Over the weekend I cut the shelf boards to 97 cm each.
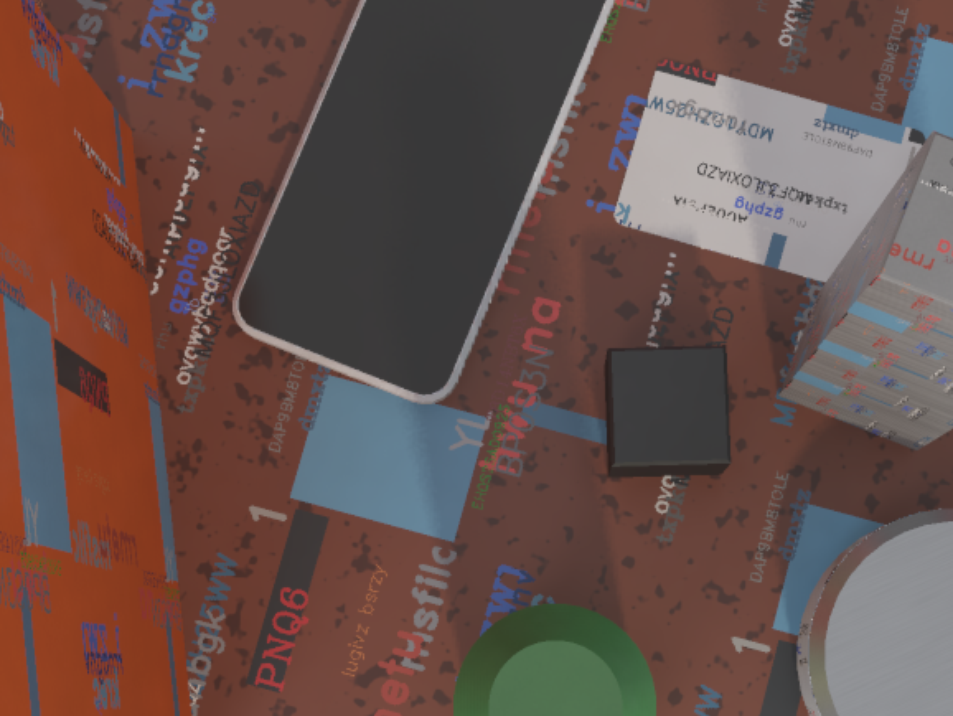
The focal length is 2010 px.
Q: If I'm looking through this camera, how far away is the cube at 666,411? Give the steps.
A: Actual size ≈ 3.5 cm
Edge pixels: (605, 413), (727, 409)
Apparent size = √((727 - 605)² + (413 - 409)²) = 122 px
Distance = focal length × actual size / apparent size = 2010 × 3.5 / 122 = 57.7 cm
